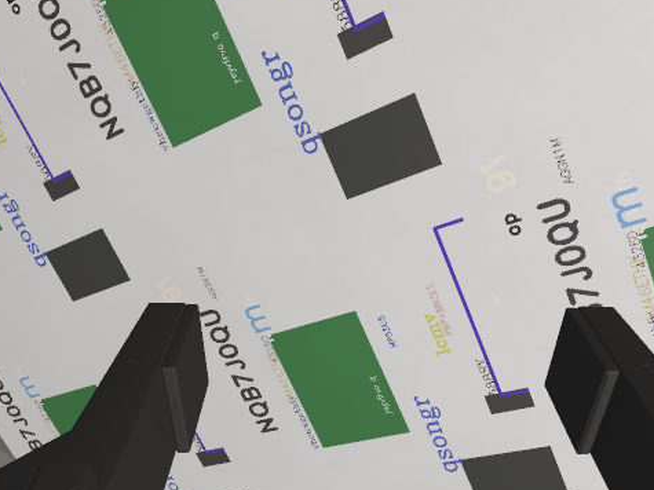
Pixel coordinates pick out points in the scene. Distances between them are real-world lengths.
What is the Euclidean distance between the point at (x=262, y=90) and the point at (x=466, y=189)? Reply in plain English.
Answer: 5.4 centimeters
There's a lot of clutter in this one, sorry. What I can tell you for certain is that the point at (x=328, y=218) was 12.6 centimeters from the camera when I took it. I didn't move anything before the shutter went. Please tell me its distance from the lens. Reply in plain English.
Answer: The answer is 12.6 centimeters.
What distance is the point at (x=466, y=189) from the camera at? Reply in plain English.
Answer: The camera is 11.4 centimeters from the point at (x=466, y=189).
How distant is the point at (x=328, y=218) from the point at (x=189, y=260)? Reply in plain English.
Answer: I get 4.1 centimeters.
